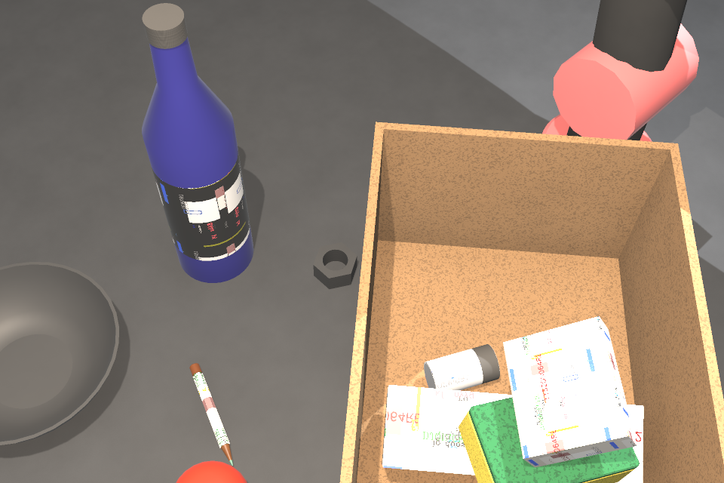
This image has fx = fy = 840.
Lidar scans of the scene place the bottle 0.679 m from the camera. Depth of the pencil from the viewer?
about 0.745 m
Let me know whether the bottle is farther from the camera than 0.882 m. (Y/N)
N
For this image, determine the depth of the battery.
about 0.743 m
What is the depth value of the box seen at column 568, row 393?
about 0.595 m
